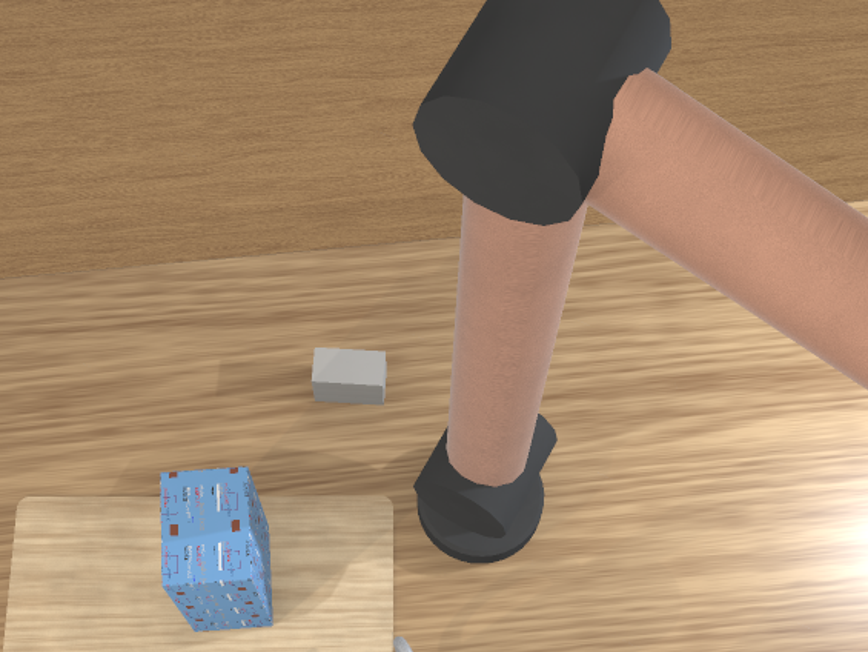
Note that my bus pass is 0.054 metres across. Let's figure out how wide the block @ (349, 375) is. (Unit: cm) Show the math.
Distance from the camera ≈ 129.5 cm
Edges: (312, 373), (384, 378)
Size in the image = √((384 - 312)² + (378 - 373)²) = 72 px
Focal length ≈ 1360 px
Physical size = distance from the camera × size in the image / focal length = 129.5 × 72 / 1360 = 6.9 cm
